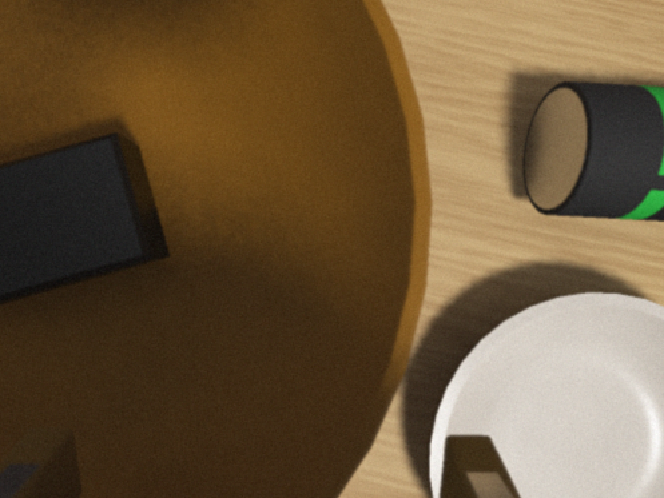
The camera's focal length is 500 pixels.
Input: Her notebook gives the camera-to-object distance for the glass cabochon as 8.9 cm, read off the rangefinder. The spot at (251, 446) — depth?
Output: Roughly 10.9 cm
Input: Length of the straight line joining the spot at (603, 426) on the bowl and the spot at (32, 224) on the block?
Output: Roughly 15.6 cm
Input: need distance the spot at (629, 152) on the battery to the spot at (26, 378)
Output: Roughly 15.8 cm
